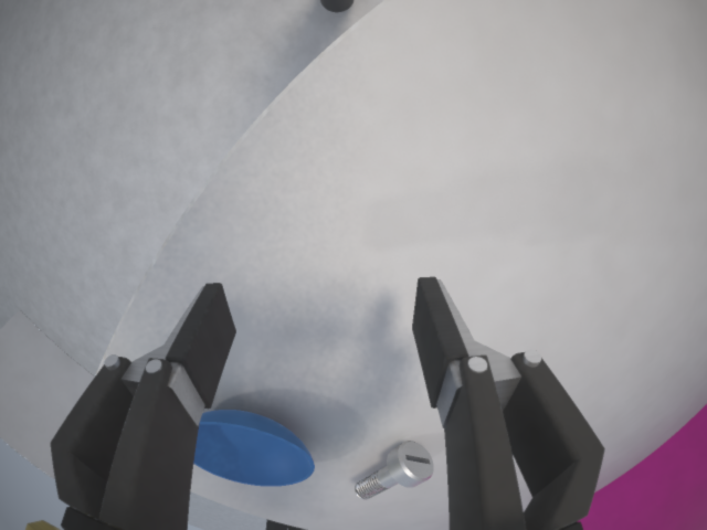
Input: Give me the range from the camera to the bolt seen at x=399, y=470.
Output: 20.2 cm
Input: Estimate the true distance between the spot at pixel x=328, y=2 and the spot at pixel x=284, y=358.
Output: 78.9 cm
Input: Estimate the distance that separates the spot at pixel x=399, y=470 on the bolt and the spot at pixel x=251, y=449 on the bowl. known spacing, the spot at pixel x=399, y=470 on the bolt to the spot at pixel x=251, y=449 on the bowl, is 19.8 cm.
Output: 19.8 cm
